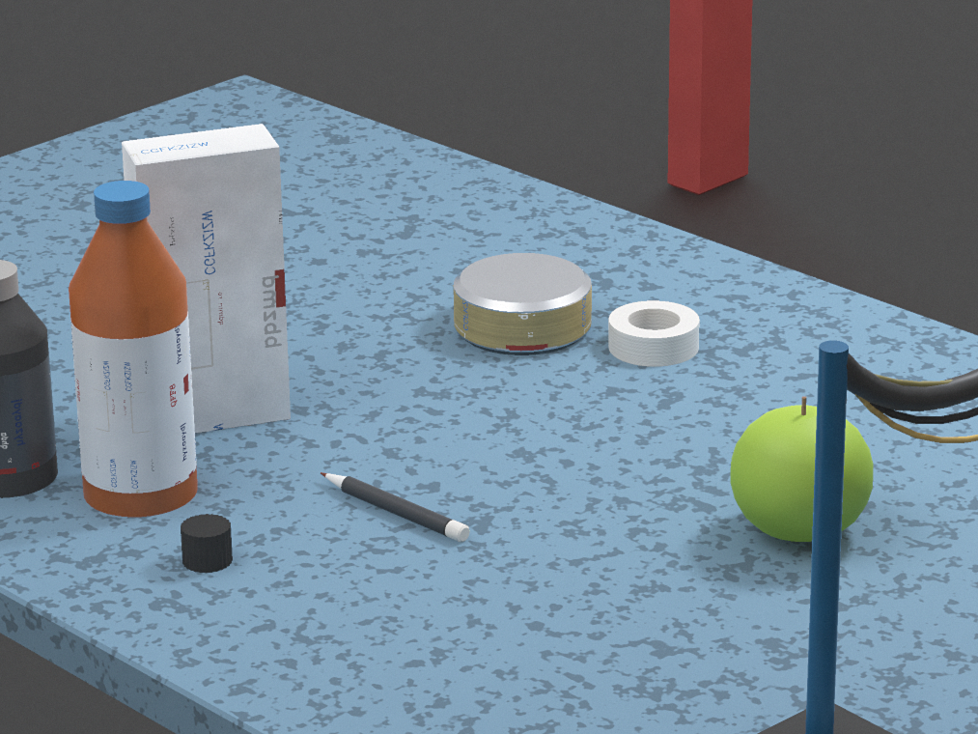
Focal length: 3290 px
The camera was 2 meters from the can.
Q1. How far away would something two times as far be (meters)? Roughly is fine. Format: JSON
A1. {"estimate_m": 4}

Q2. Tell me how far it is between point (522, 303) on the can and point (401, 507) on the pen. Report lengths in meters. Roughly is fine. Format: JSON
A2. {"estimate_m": 0.2}

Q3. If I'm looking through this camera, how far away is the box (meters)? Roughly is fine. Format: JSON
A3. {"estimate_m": 1.9}

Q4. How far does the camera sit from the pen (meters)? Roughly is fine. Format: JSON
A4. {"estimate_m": 1.8}

